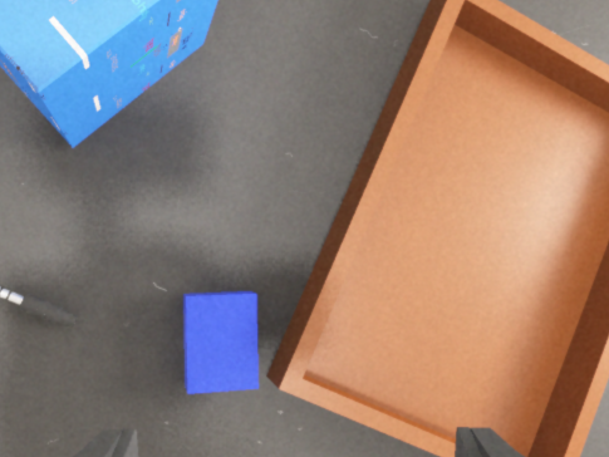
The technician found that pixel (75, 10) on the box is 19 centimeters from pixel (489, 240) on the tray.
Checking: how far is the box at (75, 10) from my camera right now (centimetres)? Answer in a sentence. The camera is 15.7 centimeters from the box at (75, 10).
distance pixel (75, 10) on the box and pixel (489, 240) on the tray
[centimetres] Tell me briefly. Straight line: 19 centimeters.
